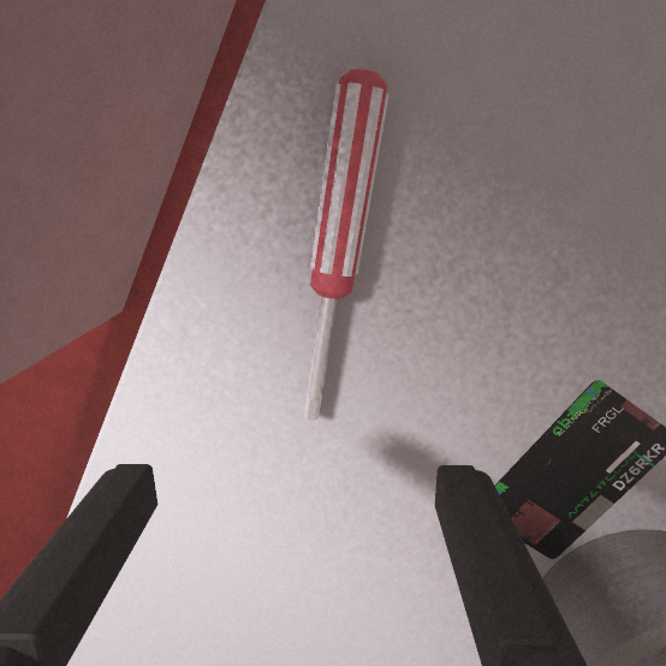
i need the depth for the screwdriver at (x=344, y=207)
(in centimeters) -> That's 16.3 centimeters.
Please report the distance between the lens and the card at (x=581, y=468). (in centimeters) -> 21.6 centimeters.
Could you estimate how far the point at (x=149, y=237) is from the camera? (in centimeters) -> Depth: 110.1 centimeters.
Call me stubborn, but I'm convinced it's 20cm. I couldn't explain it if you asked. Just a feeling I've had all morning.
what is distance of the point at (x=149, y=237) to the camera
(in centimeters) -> Maybe 110.1 centimeters.
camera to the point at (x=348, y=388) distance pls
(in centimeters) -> I'd estimate 20.5 centimeters.
